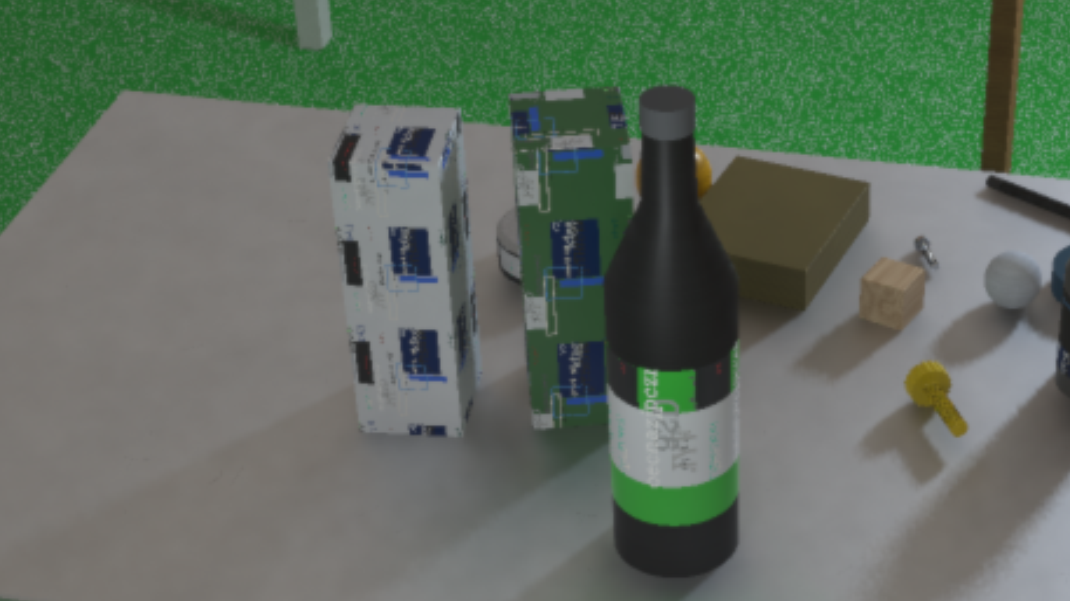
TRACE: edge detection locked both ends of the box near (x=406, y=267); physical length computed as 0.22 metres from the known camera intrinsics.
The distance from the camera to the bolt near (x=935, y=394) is 1.55 metres.
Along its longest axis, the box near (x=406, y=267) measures 0.22 metres.
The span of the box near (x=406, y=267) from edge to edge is 0.09 metres.
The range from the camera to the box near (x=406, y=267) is 1.47 metres.
